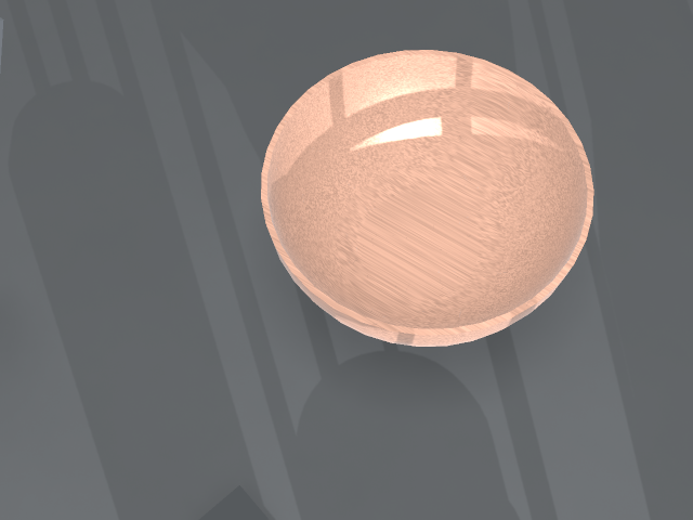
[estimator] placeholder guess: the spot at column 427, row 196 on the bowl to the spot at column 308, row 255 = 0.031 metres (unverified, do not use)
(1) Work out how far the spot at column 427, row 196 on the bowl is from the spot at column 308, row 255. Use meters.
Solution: 0.08 metres
